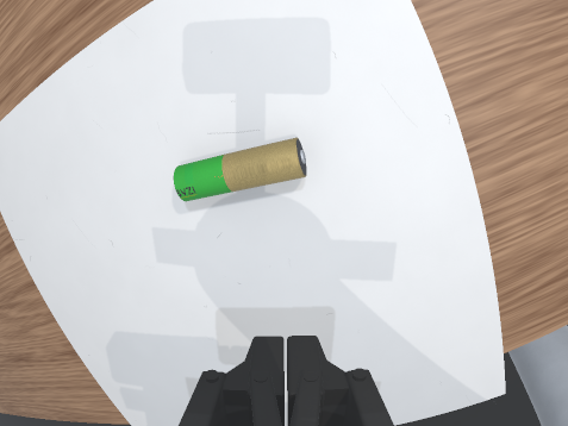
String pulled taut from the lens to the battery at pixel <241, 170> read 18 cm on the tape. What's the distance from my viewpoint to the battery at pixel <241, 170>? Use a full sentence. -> Measured from the camera, the battery at pixel <241, 170> is 18 cm away.
